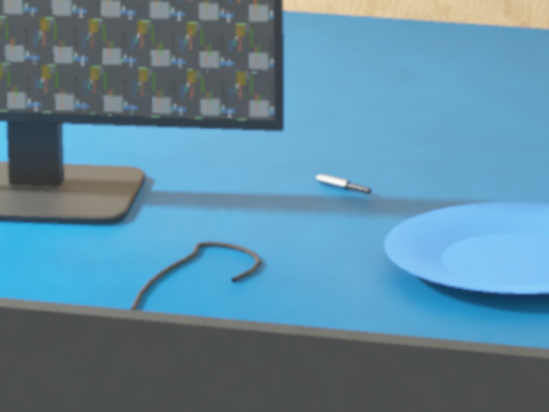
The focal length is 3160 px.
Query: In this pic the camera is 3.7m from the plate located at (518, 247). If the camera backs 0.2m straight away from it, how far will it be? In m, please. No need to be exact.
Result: Going by the figure you gave, it's 3.9m.
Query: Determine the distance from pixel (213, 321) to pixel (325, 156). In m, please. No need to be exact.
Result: It comes to 1.1m.
